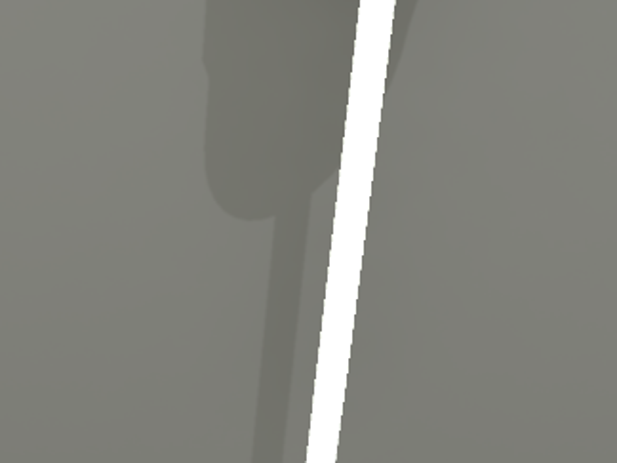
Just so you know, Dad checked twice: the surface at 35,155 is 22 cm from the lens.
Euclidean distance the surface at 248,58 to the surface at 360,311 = 5 cm
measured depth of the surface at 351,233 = 21 cm
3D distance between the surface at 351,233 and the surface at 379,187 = 2 cm
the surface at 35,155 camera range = 22 cm
